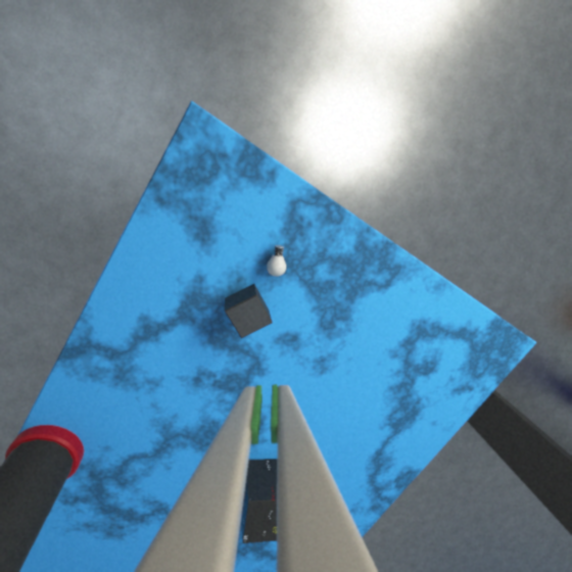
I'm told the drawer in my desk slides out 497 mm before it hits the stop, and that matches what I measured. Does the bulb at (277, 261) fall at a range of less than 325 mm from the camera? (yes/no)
No.

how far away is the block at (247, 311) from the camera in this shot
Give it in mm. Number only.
400

